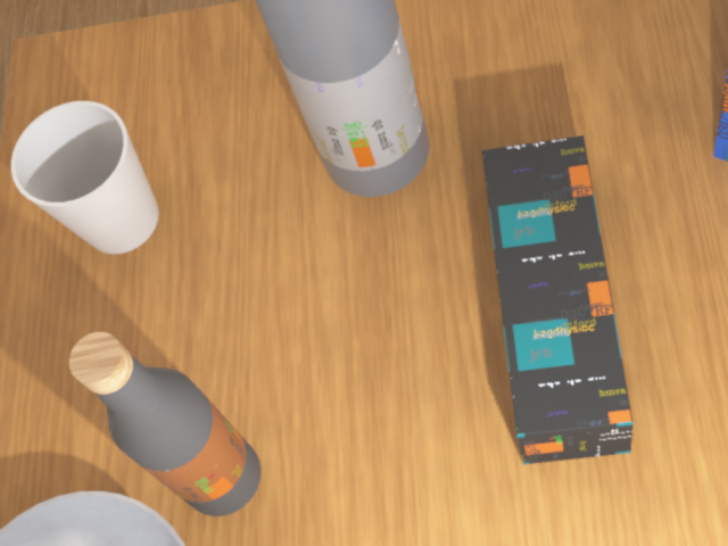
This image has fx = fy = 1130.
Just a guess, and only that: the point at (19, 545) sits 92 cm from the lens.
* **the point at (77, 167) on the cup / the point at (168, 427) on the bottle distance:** 32 cm
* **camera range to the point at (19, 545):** 78 cm
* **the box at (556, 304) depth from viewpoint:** 76 cm
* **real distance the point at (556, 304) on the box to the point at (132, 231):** 35 cm
